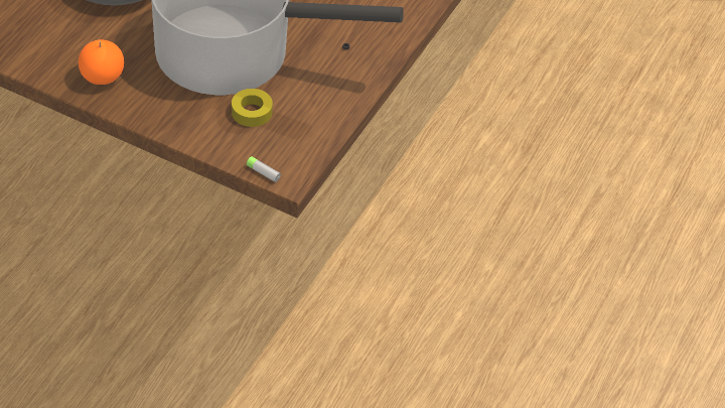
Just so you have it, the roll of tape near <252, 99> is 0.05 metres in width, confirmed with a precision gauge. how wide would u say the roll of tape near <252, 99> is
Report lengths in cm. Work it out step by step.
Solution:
True size ≈ 5.0 cm (given)
Answer: 5.0 cm
